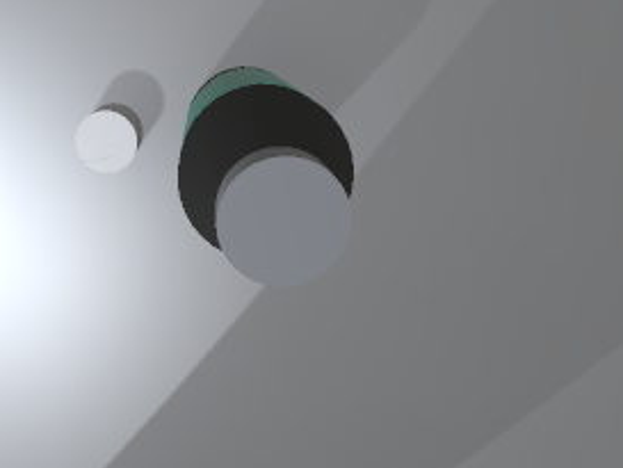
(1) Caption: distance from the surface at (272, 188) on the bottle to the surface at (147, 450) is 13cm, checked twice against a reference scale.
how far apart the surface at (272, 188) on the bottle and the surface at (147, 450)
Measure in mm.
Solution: 130 mm
